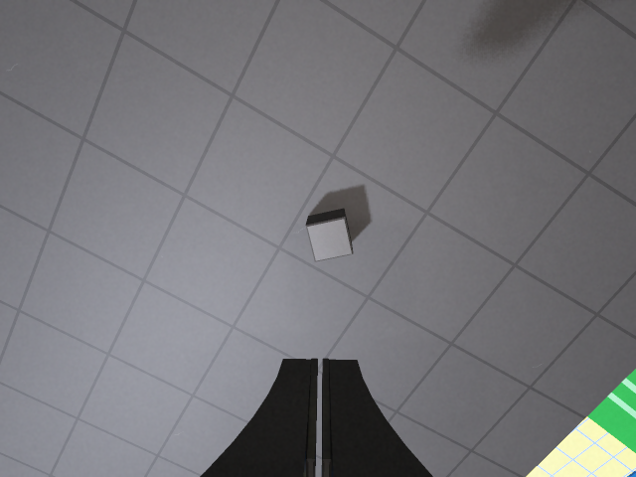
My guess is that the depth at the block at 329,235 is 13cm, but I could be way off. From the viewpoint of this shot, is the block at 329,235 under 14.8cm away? Nope.
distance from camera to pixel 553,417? Approx. 23.9cm.
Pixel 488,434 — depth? Approx. 24.5cm.
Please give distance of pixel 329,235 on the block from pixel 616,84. Approx. 15.1cm.
